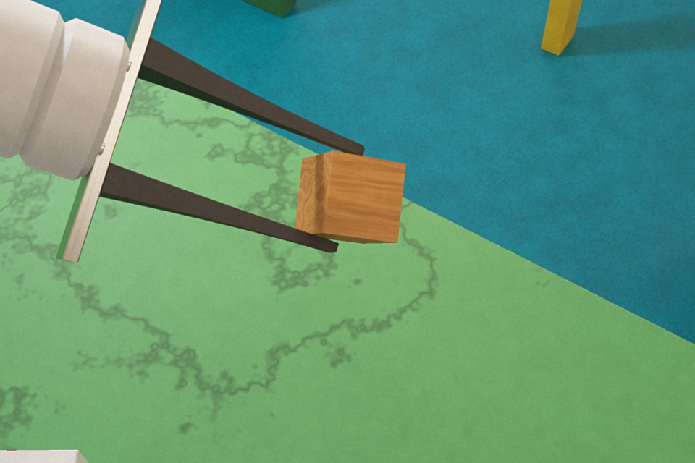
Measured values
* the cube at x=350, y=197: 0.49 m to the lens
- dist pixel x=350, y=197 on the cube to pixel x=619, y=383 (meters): 0.322
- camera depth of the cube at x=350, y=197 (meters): 0.49
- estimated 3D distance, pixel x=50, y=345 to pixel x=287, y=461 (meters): 0.229
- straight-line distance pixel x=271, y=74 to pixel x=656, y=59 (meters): 1.031
